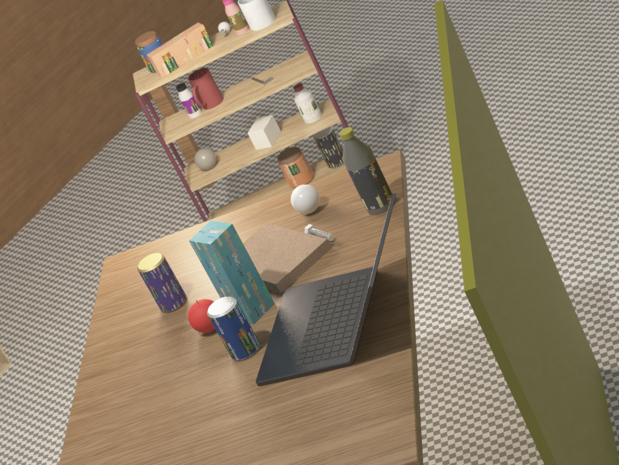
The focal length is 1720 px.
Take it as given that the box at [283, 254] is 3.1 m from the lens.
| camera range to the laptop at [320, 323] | 2.88 m |
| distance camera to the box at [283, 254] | 3.1 m |
